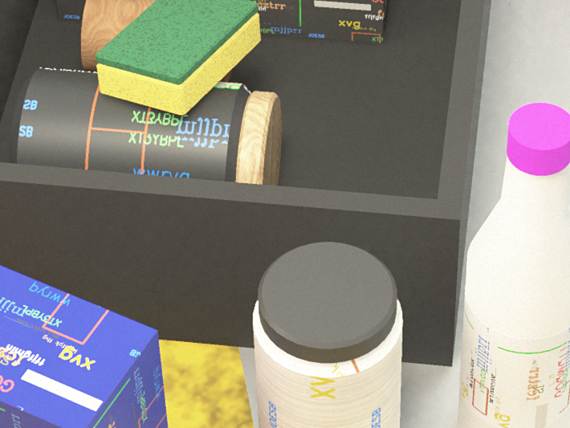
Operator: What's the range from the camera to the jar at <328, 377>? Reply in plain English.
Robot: Somewhere near 100.9 cm.
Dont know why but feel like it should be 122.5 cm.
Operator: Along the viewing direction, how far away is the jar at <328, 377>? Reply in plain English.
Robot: I'd estimate 100.9 cm.
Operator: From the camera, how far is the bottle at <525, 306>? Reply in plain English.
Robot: 101.2 cm from the camera.
